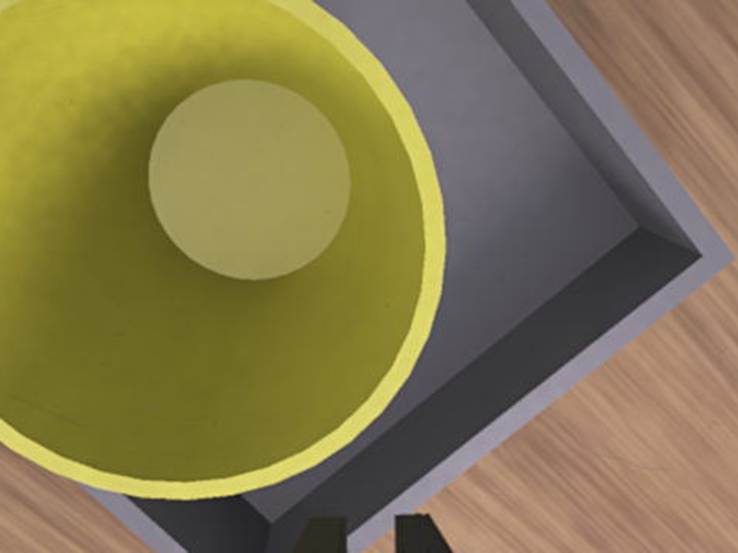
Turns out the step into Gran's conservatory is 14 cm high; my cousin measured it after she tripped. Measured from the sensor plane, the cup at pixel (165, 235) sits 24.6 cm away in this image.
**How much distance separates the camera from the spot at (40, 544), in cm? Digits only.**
28.8

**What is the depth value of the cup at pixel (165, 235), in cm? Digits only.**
24.6

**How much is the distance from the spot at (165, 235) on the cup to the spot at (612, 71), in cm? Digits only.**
16.6

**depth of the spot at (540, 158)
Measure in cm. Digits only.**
24.8

